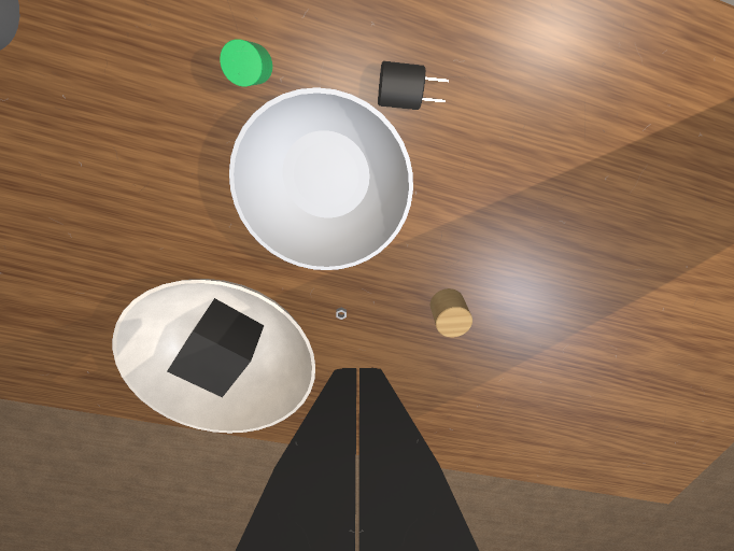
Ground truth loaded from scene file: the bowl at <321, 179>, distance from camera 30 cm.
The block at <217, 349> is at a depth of 31 cm.
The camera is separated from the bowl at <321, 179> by 30 cm.
